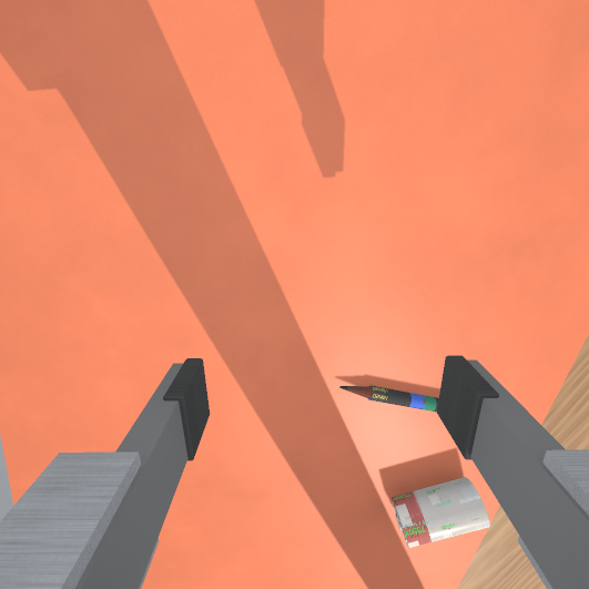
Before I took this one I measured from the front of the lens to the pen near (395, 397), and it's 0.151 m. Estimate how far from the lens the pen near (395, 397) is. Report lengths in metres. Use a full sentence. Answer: Along the camera's viewing axis, the pen near (395, 397) is 0.151 m out.
